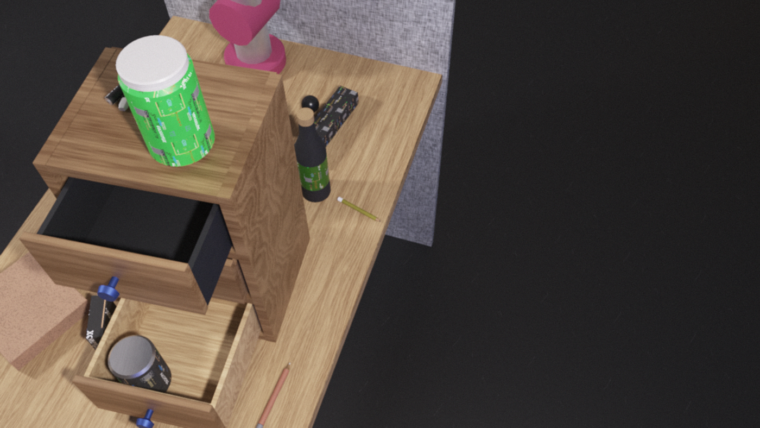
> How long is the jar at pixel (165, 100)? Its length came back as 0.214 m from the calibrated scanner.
It's 0.214 m.
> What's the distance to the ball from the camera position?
It's 1.995 m away.
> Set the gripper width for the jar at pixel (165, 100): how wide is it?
0.11 m
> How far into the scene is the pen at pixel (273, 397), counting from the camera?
Depth: 1.553 m.
